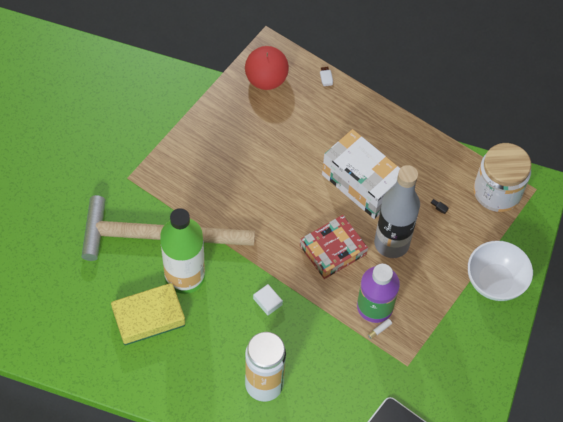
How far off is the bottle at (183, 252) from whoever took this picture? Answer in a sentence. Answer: The distance from the camera to the bottle at (183, 252) is 1.97 m.
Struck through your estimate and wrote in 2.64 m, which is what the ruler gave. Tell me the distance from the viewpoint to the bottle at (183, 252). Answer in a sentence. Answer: The bottle at (183, 252) sits 2.64 m from the camera.
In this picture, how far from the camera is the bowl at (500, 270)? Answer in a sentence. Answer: The range from the camera to the bowl at (500, 270) is 2.86 m.
